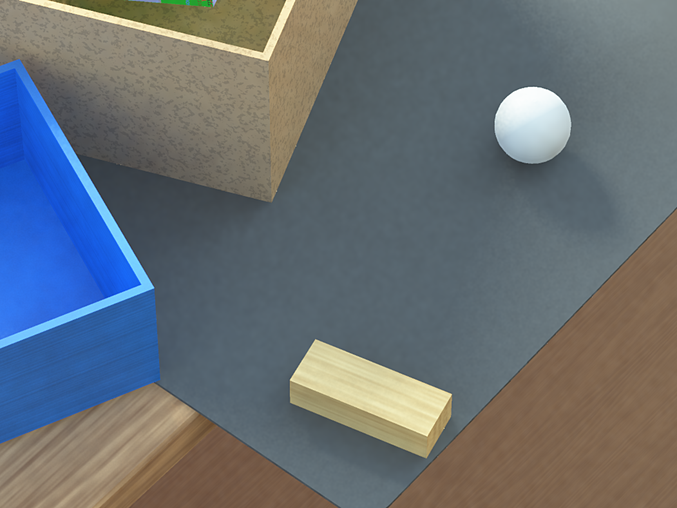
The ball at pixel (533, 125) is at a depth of 195 cm.
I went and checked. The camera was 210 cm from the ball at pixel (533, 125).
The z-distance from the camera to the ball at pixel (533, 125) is 210 cm.
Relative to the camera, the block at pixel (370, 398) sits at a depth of 200 cm.
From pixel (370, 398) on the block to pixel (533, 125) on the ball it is 21 cm.
